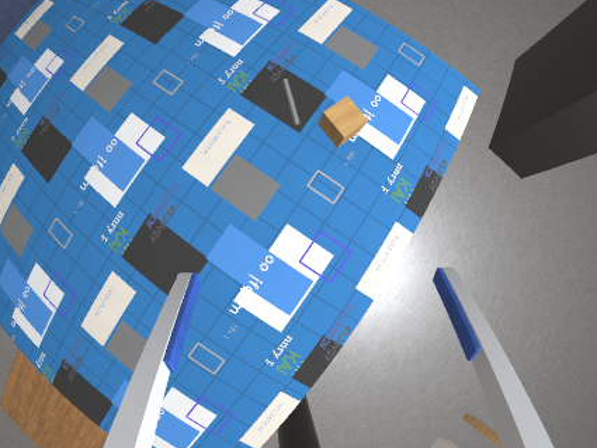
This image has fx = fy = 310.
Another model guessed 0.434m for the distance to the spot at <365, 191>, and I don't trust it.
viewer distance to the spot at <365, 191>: 0.399m.
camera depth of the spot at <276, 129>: 0.393m.
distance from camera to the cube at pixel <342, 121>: 0.36m.
